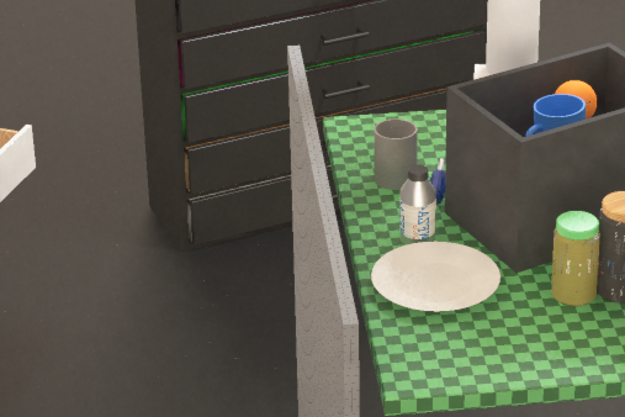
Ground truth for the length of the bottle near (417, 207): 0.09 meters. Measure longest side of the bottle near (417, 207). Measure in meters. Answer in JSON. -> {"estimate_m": 0.09}
